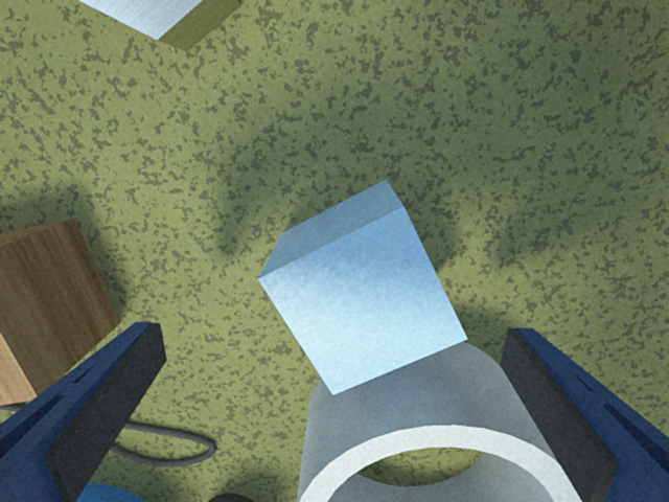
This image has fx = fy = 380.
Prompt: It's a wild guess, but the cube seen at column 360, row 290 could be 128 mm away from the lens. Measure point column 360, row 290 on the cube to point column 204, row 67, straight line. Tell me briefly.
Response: Somewhere around 87 mm.

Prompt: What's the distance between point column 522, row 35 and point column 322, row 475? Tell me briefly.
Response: It comes to 146 mm.

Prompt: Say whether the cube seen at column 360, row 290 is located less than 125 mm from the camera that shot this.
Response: Yes

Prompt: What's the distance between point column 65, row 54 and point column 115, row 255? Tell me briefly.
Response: My estimate is 68 mm.

